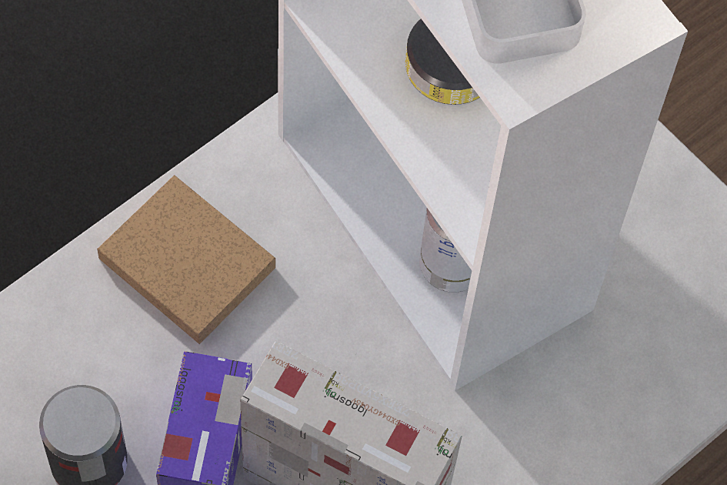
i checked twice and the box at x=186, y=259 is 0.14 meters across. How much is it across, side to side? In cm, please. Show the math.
Physical span = 14.0 cm, as given
There's nothing to calculate: the width is 14.0 cm.
